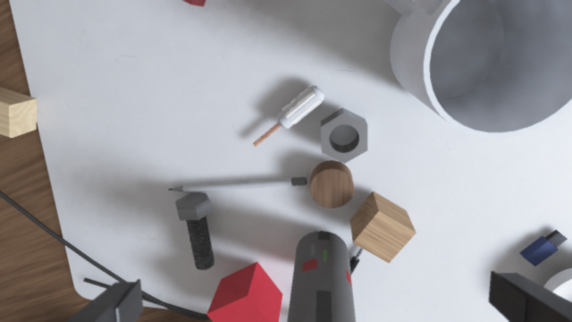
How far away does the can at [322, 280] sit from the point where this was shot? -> about 27.1 cm
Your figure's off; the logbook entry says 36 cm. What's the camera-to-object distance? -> 36 cm
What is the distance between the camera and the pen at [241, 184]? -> about 43.1 cm
